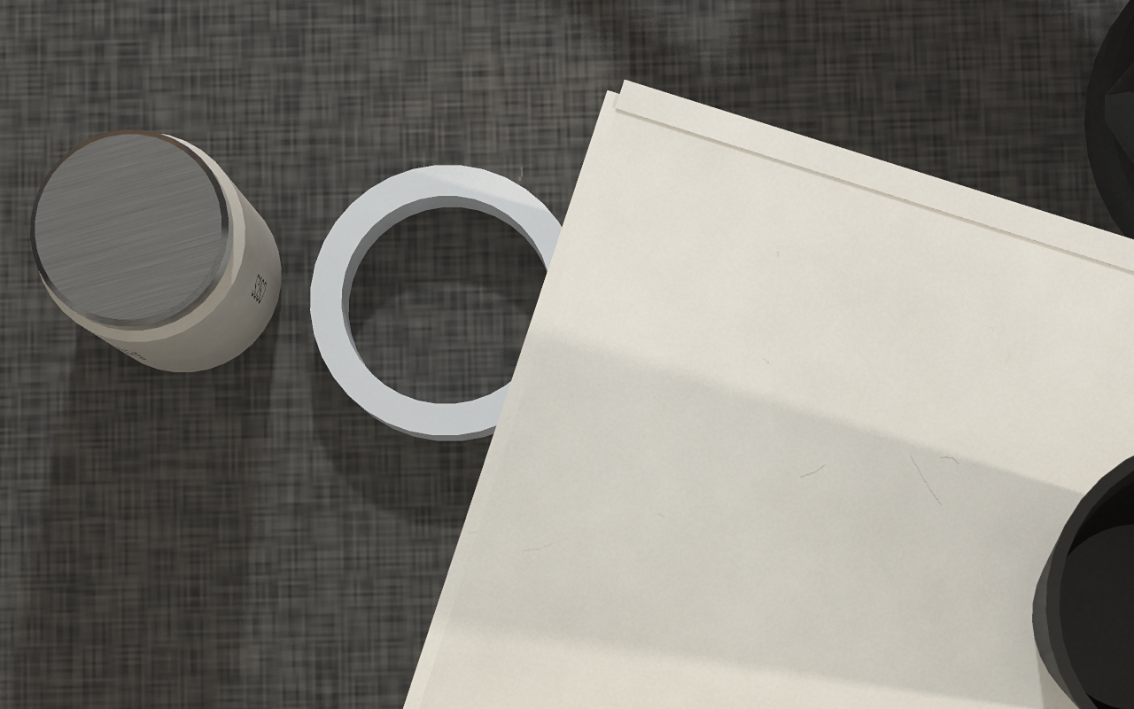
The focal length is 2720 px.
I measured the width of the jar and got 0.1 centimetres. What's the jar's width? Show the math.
0.1 centimetres can't be right, so I'll go by the picture.
Distance ≈ 90.9 cm
Endpoints: (73, 320), (235, 185)
Apparent span = √((235 - 73)² + (320 - 185)²) = 211 px
Real span = distance · apparent span / focal length = 90.9 · 211 / 2720 = 7.1 cm
